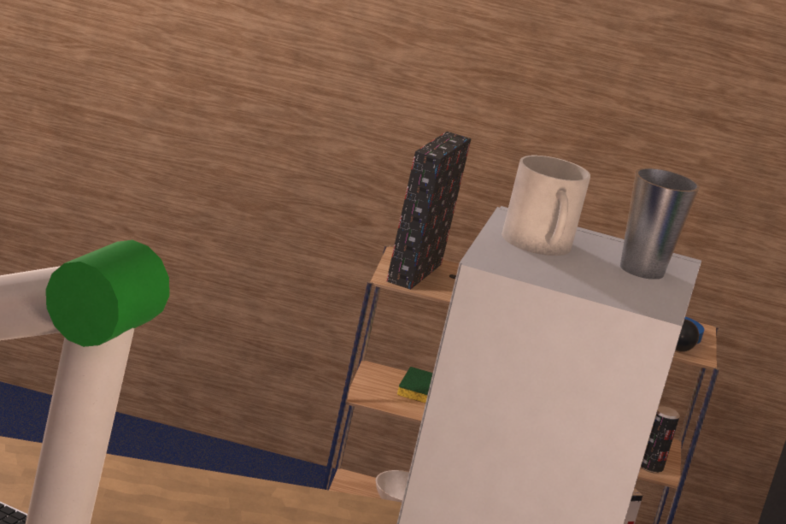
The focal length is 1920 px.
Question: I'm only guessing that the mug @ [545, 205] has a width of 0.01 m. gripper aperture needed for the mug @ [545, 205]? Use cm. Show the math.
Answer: Distance ≈ 225.3 cm
Edge pixels: (511, 196), (580, 214)
Size in the image = √((580 - 511)² + (214 - 196)²) = 71 px
Physical size = distance × size in the image / focal length = 225.3 × 71 / 1920 = 8.3 cm
